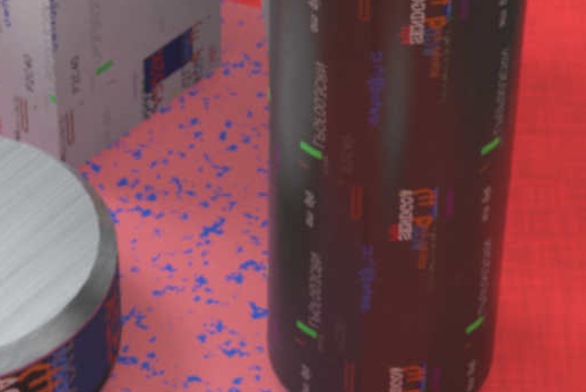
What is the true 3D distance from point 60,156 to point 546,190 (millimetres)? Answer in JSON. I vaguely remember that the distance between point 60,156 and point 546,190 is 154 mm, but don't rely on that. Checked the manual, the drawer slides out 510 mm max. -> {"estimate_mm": 124}
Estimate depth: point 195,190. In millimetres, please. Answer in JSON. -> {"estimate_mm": 597}
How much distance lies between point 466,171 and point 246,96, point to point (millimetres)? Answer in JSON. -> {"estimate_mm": 149}
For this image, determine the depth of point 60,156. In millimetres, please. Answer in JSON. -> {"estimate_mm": 593}
